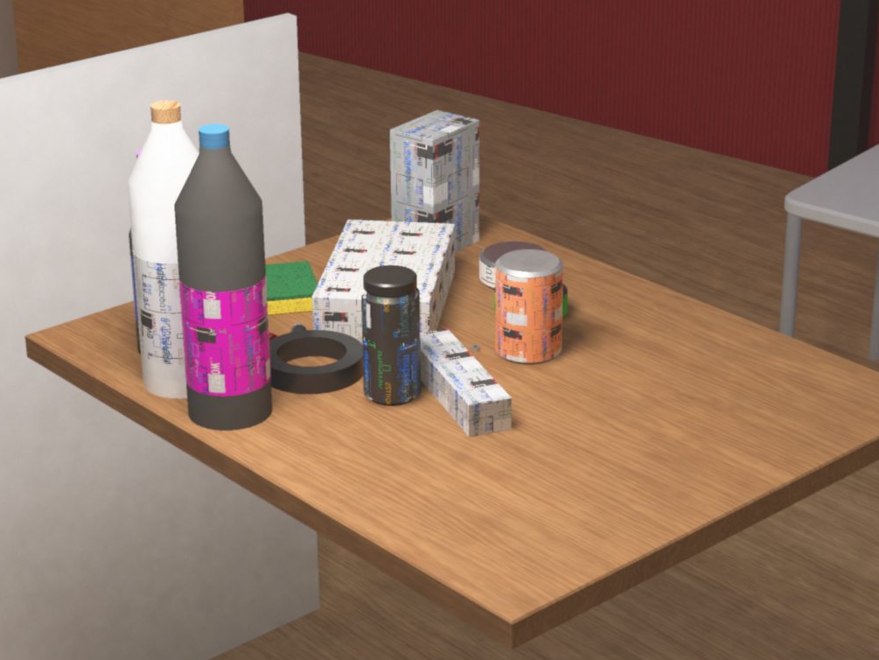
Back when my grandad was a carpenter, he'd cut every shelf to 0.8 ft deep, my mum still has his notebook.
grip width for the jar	0.2 ft.
